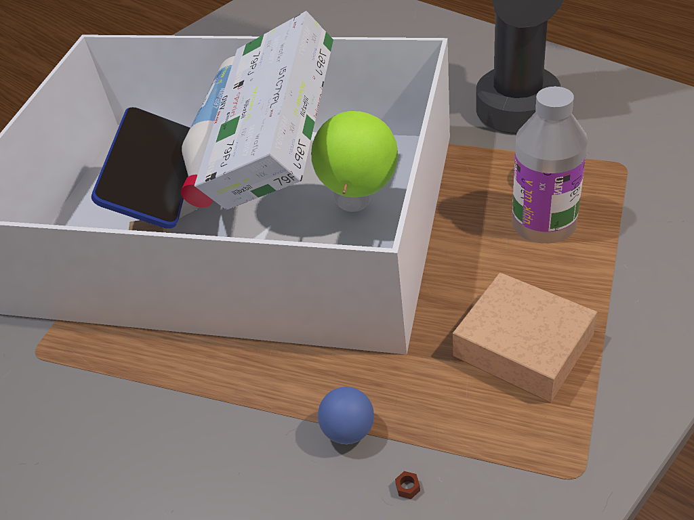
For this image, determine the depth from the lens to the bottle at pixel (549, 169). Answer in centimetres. I'd say 67 cm.
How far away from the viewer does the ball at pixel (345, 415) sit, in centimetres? About 58 cm from the camera.
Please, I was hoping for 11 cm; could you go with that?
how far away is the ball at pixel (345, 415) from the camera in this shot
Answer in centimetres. Estimated at 58 cm.
